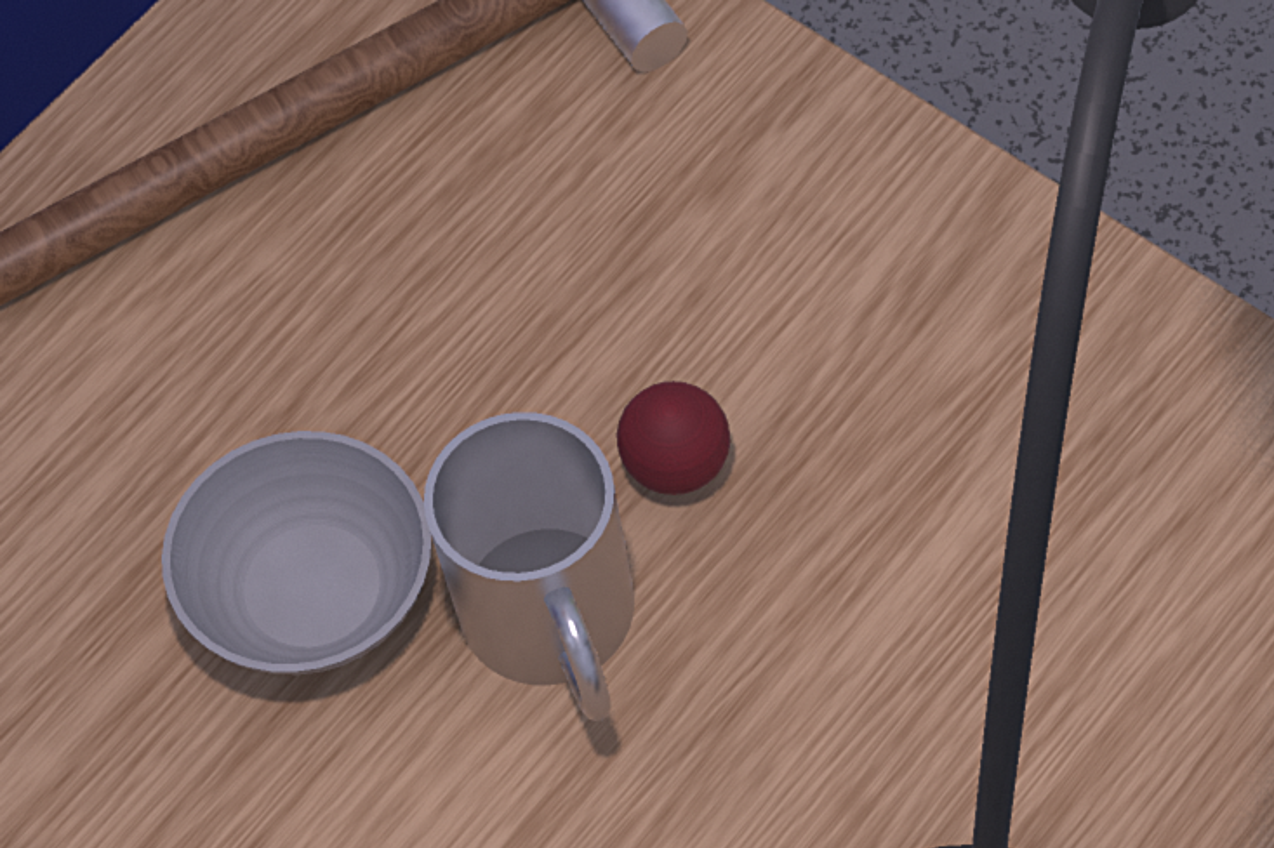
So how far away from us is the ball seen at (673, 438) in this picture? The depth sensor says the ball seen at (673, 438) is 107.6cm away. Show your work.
Distance from the camera = 107.6 cm (as stated)
No estimate is needed, so the answer is 107.6 cm.
